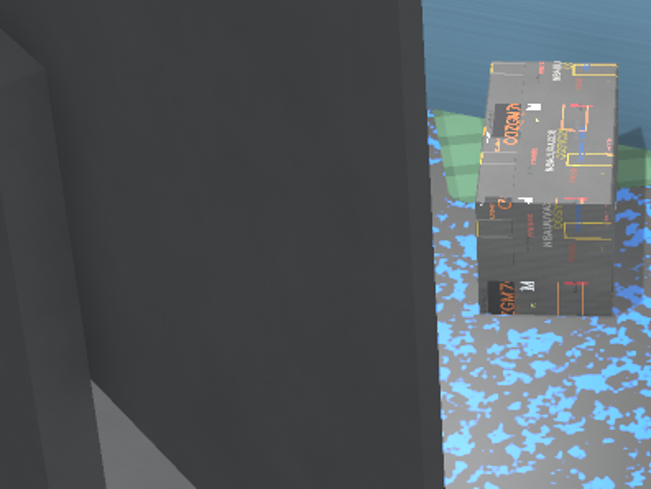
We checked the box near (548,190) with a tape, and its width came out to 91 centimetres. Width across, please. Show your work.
91 centimetres can't be right, so I'll go by the picture.
Distance from the camera: about 125.5 cm
Edges: (477, 187), (615, 189)
Span in pixels = sqrt((615 - 477)^2 + (189 - 187)^2) = 138 px
Focal length: about 2610 px
Actual span = distance from the camera * span in pixels / focal length = 125.5 * 138 / 2610 = 6.6 cm
